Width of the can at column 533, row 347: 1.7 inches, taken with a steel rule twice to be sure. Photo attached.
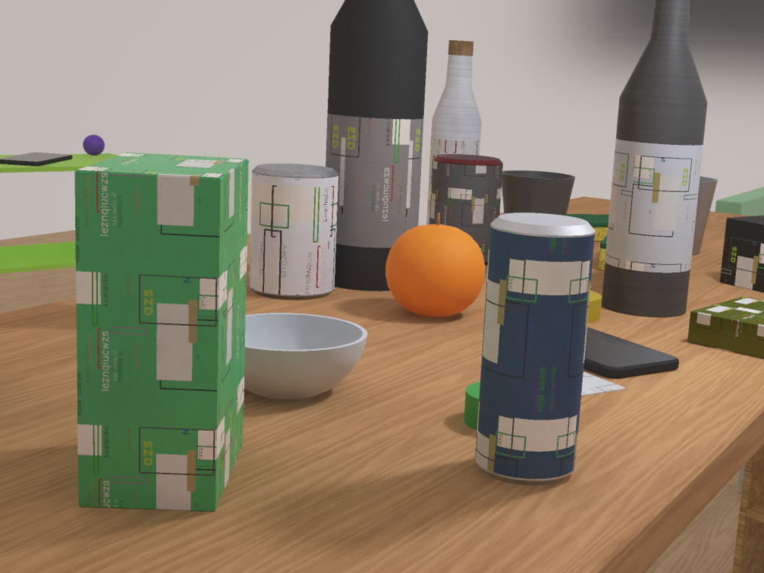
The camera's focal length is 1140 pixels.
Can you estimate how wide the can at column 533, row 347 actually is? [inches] 1.7 inches
